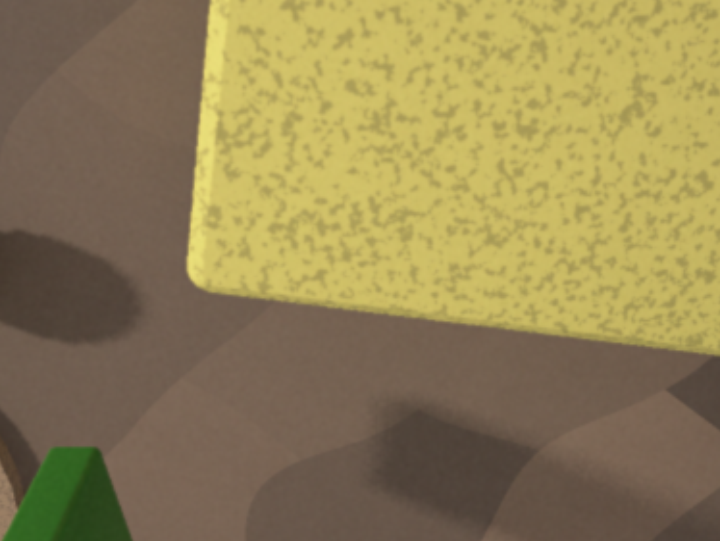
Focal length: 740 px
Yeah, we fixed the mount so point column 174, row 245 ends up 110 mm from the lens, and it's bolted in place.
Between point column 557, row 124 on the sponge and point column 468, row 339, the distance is 55 mm.
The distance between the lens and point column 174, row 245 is 110 mm.
